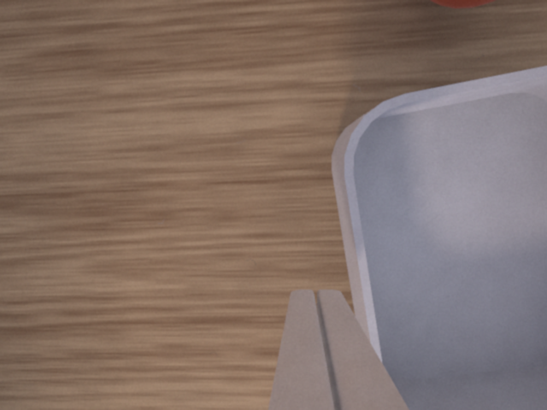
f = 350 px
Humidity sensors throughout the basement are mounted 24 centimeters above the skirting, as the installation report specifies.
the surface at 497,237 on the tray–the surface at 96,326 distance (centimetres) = 16.6
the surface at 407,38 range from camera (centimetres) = 12.7
